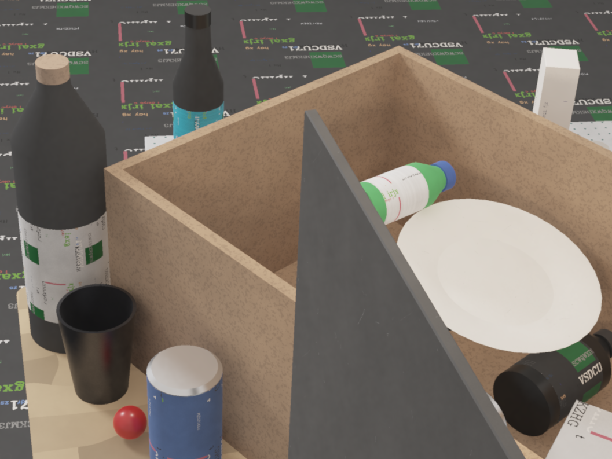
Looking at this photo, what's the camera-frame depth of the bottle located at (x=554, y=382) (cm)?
120.4 cm
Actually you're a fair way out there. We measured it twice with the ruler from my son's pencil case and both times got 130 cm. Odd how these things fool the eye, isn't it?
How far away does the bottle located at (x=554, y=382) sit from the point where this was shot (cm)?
130 cm
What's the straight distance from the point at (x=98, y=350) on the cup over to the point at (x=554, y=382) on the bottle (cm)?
46.4 cm
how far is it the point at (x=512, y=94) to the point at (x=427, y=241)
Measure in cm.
235.4 cm
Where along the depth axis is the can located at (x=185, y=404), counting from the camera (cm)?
118.7 cm
